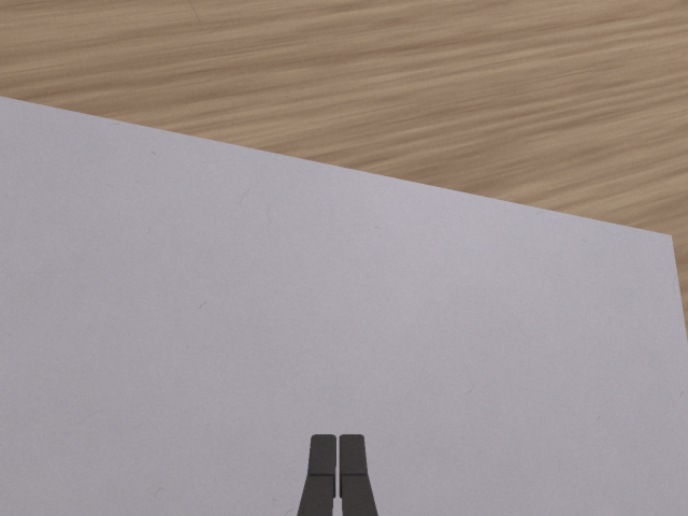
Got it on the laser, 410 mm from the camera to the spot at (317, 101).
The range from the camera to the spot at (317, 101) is 410 mm.
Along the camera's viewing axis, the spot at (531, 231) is 384 mm out.
